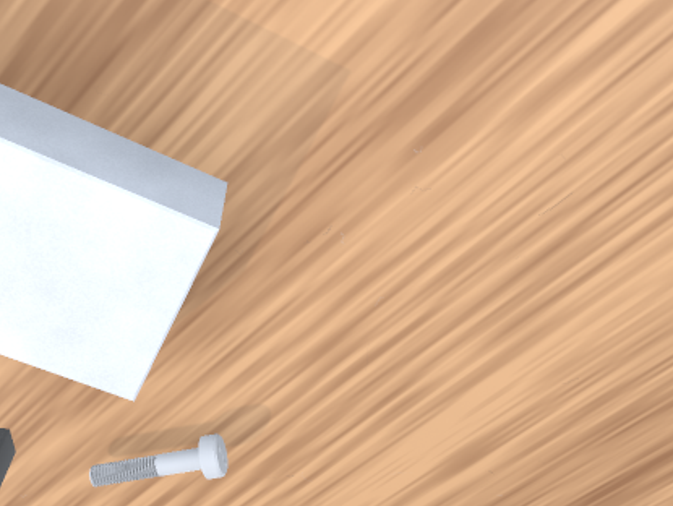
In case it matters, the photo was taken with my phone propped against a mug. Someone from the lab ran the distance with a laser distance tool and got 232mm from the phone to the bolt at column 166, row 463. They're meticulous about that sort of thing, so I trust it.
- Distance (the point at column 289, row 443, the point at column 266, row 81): 117mm
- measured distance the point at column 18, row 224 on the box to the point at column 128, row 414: 85mm
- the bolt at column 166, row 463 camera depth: 232mm
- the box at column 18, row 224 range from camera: 169mm
